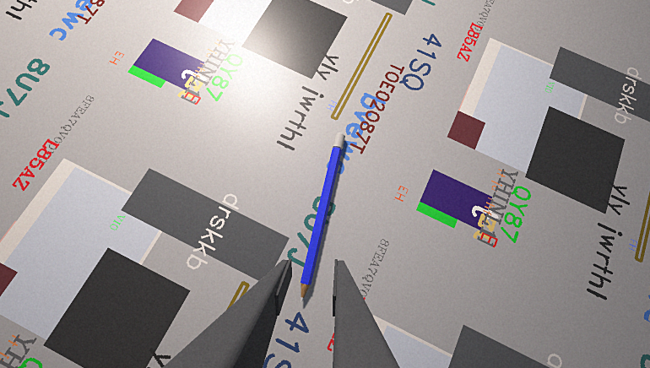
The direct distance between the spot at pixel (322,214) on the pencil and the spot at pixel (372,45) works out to 15.9 centimetres.
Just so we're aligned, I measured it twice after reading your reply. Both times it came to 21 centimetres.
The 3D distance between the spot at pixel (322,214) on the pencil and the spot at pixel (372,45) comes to 21 centimetres.
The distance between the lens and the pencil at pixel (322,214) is 29.3 centimetres.
